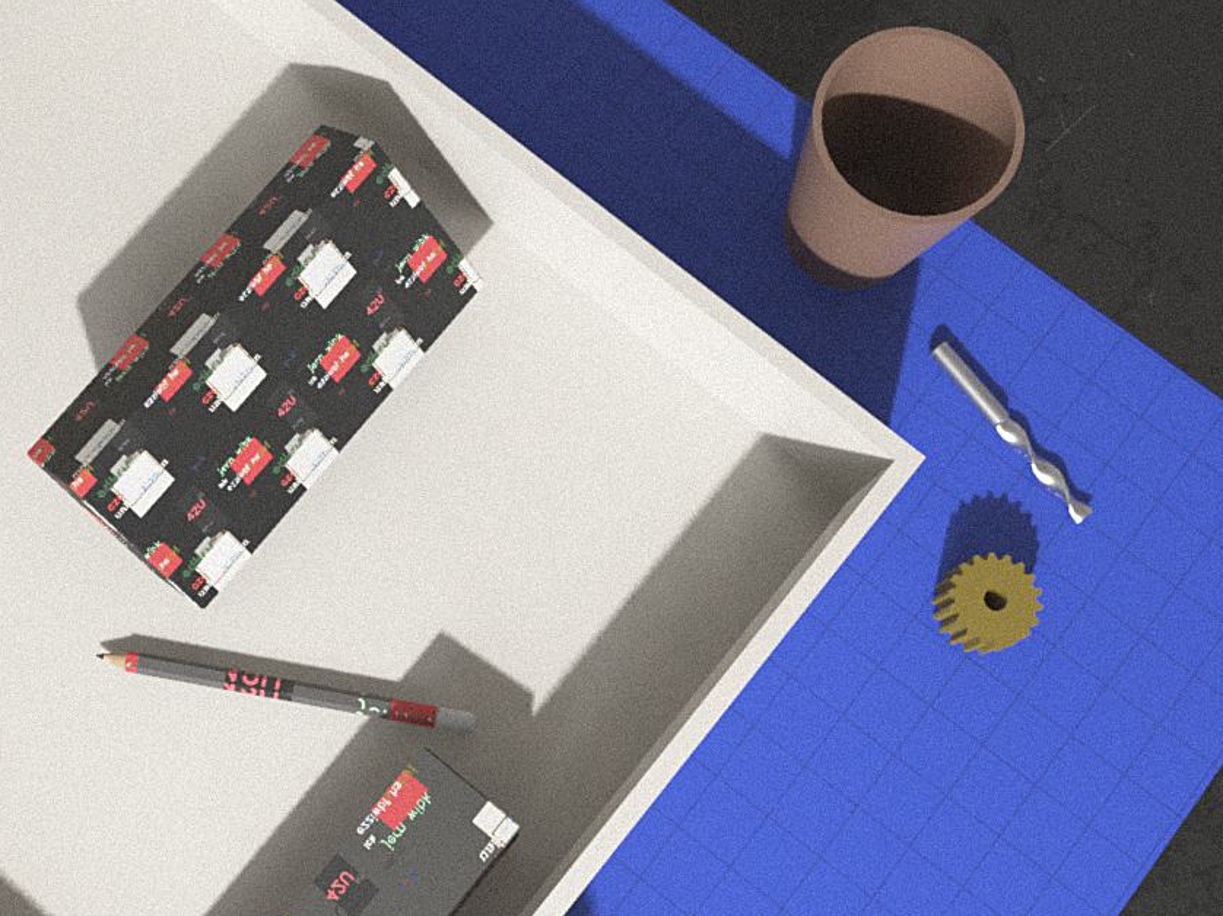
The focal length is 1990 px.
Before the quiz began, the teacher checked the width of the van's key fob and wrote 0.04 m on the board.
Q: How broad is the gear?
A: roughly 0.036 m
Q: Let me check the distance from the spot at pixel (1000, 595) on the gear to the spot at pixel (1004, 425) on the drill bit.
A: roughly 0.07 m
